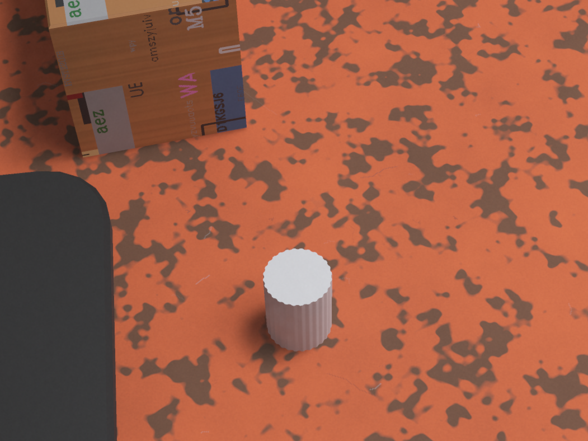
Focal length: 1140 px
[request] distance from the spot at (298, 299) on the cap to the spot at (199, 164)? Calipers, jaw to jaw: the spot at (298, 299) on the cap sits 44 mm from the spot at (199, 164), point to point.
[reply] 44 mm
